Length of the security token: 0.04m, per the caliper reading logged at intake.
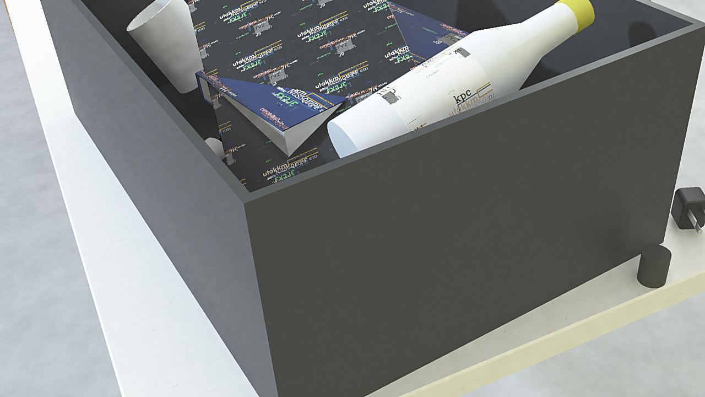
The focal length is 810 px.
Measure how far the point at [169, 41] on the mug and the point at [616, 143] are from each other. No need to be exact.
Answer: 0.51m
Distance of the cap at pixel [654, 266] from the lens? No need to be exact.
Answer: 0.7m
